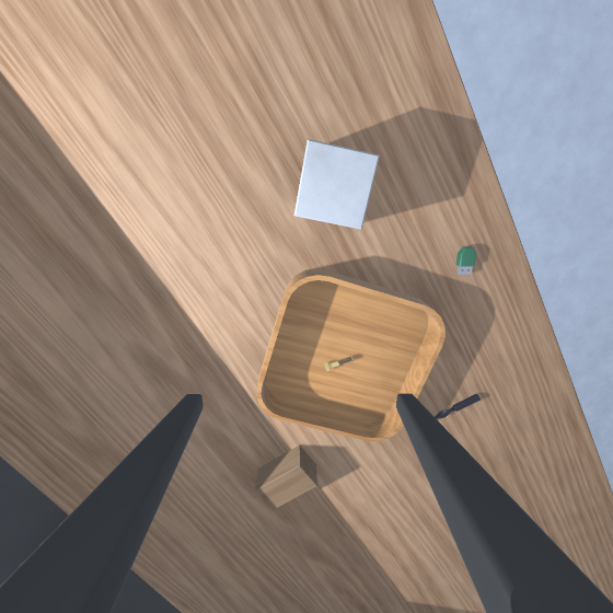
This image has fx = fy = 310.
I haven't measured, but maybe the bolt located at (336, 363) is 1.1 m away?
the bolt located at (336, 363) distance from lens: 0.343 m
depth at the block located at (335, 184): 0.242 m
